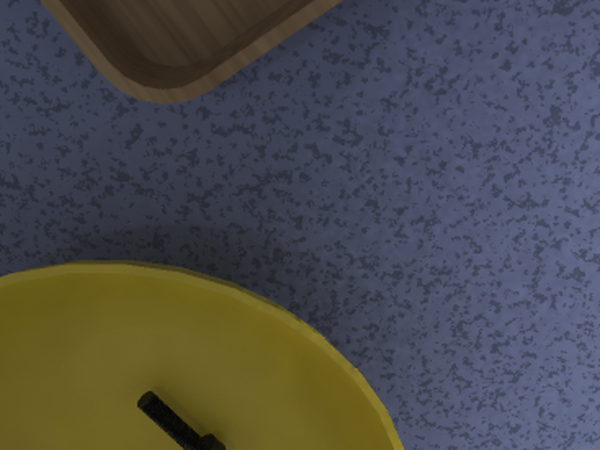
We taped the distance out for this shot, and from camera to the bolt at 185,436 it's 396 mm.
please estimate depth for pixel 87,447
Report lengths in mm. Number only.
417
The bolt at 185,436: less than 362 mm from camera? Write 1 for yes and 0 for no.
0
